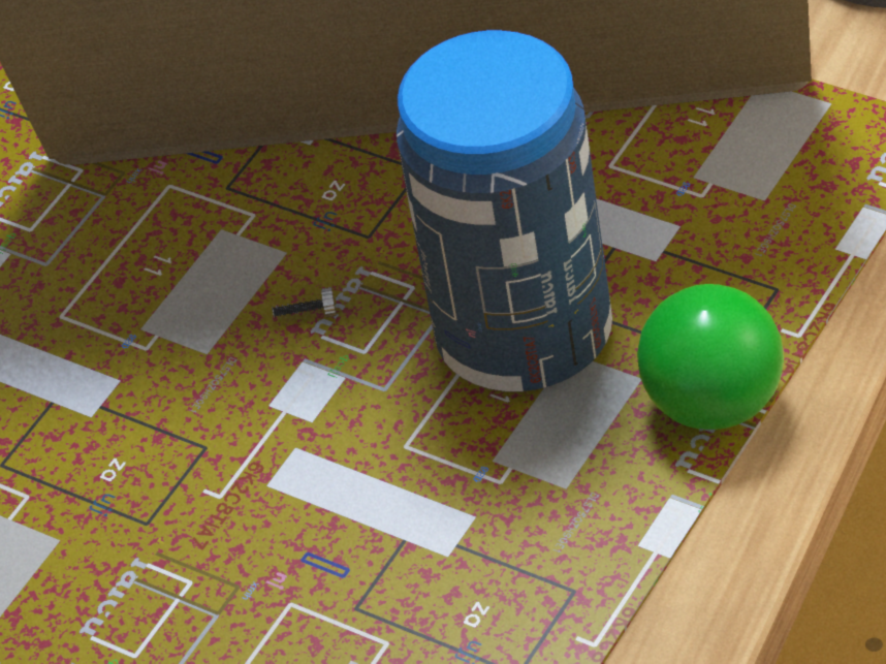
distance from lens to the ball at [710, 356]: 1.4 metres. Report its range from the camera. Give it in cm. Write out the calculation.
Distance ~ 140.0 cm (your figure)
There's nothing to calculate: the depth is 140.0 cm.
